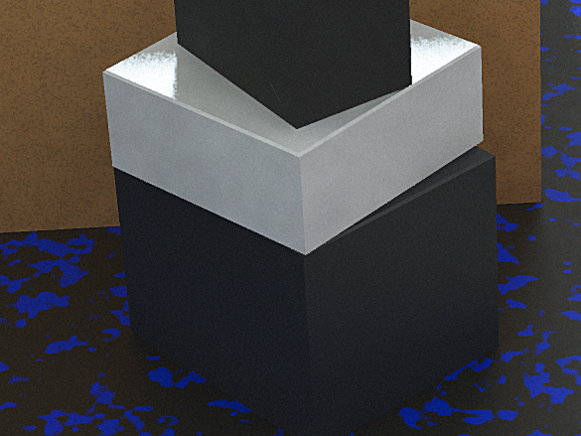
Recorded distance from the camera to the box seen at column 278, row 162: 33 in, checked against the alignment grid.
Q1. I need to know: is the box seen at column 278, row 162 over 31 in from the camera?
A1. yep

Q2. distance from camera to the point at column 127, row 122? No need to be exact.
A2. 35 in

